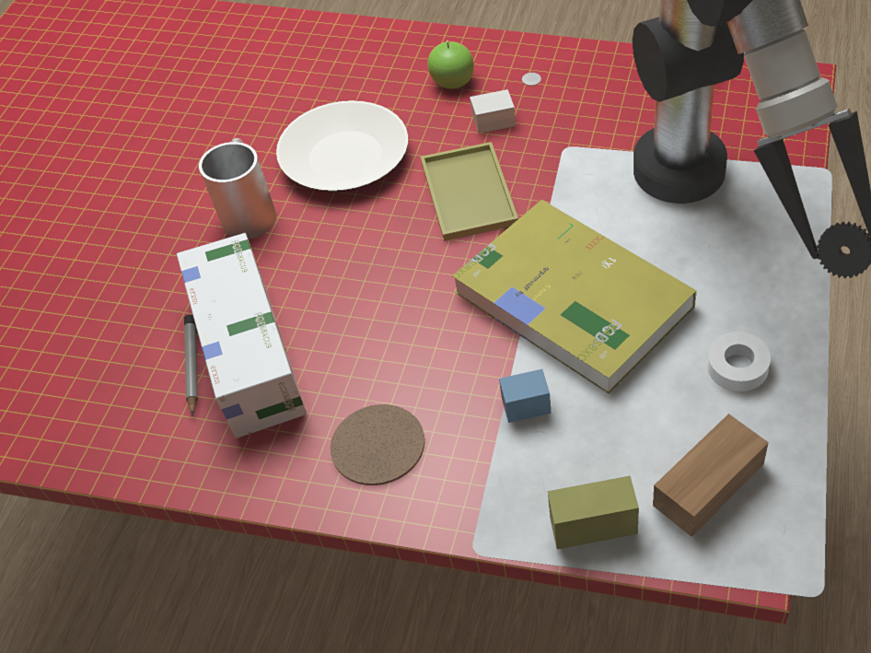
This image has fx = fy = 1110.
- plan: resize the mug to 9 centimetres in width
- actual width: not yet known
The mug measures 6 centimetres across.
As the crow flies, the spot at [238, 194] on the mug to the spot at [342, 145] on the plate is 19 centimetres.
